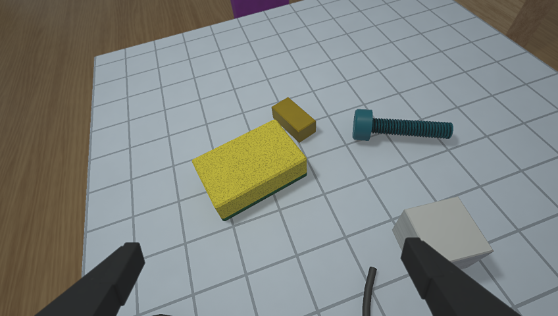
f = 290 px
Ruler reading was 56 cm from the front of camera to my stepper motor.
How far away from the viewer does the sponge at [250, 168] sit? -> 32 cm
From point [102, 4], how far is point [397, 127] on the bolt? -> 232 cm
